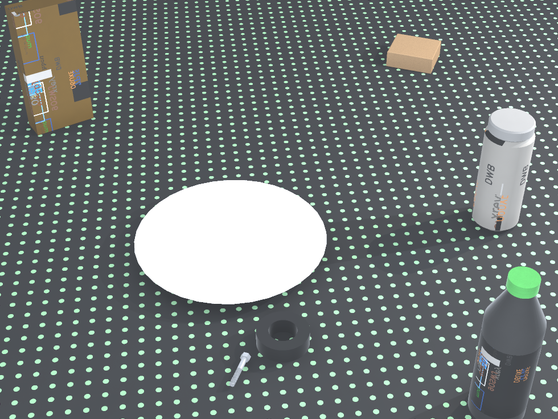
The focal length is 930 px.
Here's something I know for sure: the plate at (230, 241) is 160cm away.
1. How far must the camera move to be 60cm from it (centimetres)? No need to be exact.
It works out to 100cm.
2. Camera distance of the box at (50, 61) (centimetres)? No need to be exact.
Depth: 180cm.
